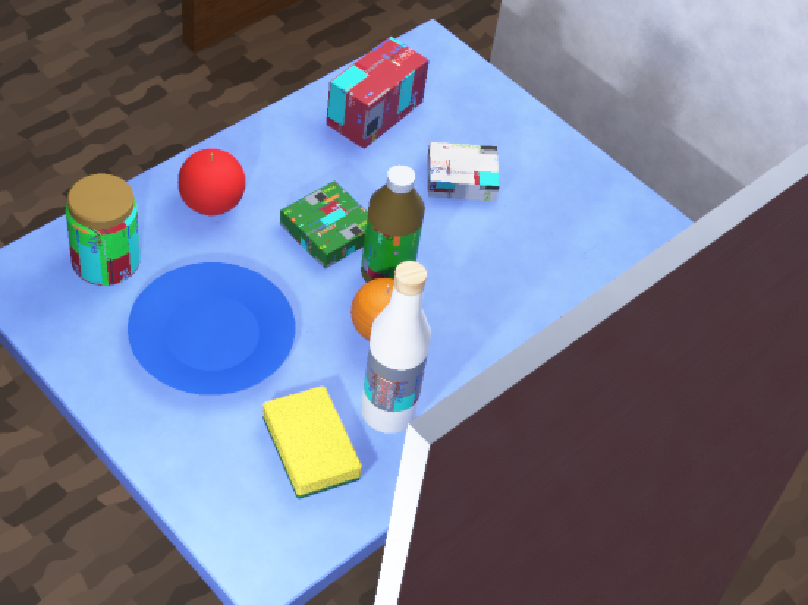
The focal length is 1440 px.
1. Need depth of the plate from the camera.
1.6 m.
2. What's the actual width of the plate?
0.18 m.
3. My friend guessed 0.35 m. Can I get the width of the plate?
0.18 m.
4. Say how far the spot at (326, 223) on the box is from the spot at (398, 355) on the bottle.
0.3 m.
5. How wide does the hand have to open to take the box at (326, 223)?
0.09 m.
